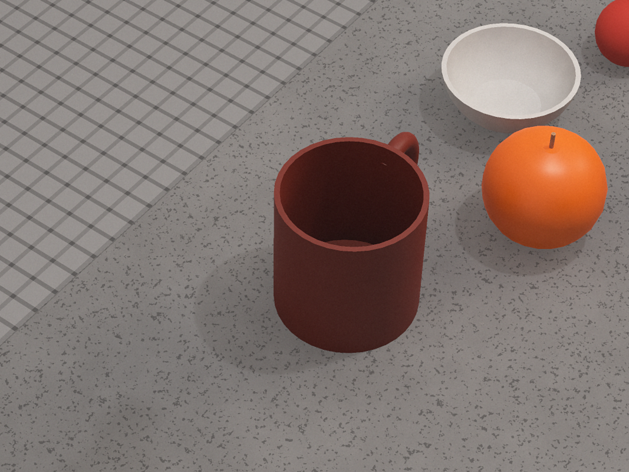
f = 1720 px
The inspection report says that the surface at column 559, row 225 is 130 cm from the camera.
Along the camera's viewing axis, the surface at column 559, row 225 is 130 cm out.
